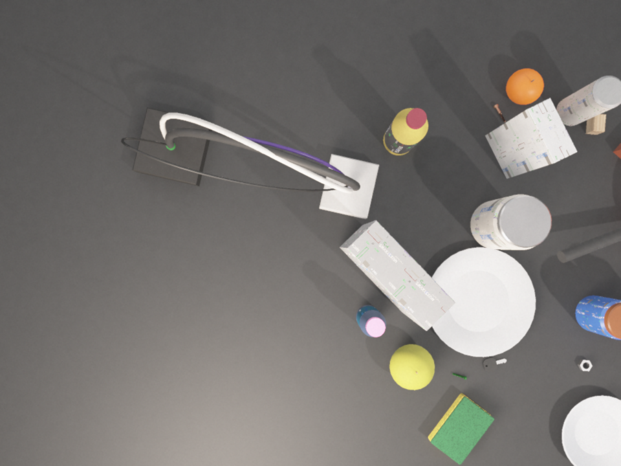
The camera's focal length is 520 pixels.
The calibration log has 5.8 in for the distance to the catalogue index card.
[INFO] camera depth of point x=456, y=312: 37.8 in
